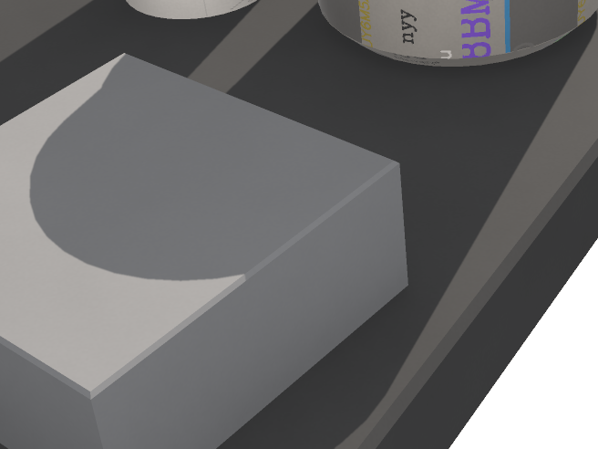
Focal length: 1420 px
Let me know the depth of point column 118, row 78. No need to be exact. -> 0.32 metres.
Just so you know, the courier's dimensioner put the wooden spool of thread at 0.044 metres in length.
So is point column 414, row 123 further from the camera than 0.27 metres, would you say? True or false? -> True.
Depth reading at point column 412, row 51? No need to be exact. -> 0.37 metres.
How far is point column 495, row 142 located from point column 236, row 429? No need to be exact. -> 0.11 metres.
